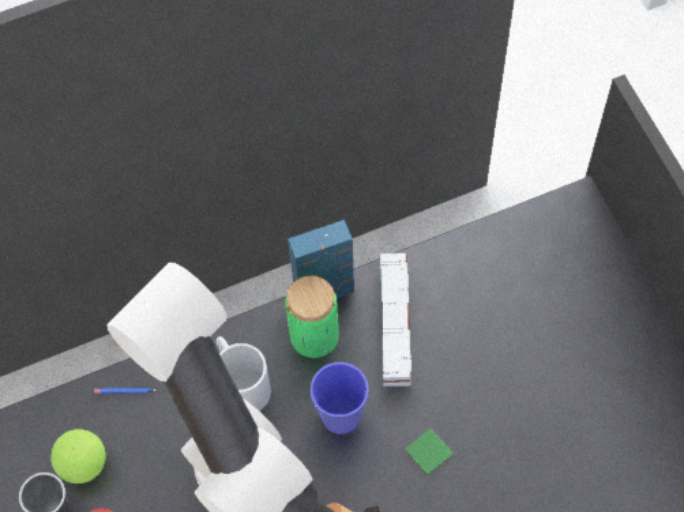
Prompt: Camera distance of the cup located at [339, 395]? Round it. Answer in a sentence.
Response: The camera depth at the cup located at [339, 395] is 2.1 m.

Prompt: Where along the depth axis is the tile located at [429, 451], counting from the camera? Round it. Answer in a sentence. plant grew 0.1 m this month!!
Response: Measured from the camera, the tile located at [429, 451] is 2.1 m away.

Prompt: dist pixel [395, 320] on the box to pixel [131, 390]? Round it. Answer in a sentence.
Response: Between pixel [395, 320] on the box and pixel [131, 390], the distance is 0.4 m.

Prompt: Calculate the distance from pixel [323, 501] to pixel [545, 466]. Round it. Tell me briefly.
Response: The 3D distance between pixel [323, 501] and pixel [545, 466] comes to 0.3 m.

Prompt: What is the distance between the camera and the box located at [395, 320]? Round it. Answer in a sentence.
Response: In camera coordinates, the box located at [395, 320] has a depth of 2.1 m.

